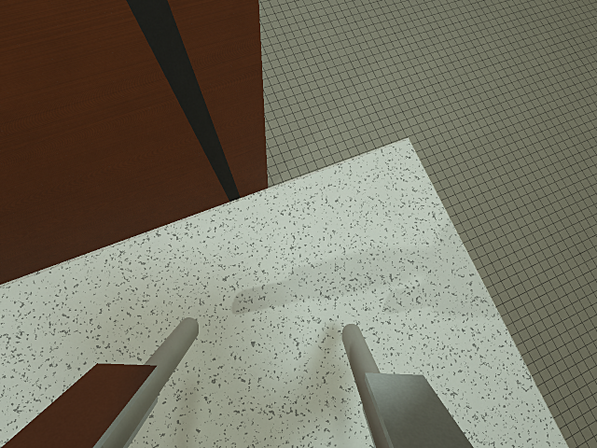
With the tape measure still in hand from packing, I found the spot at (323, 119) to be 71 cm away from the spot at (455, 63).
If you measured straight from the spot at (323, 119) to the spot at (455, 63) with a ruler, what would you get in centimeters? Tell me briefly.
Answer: You said it's 71 cm.
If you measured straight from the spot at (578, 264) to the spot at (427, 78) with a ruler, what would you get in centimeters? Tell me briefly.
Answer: 100.3 cm
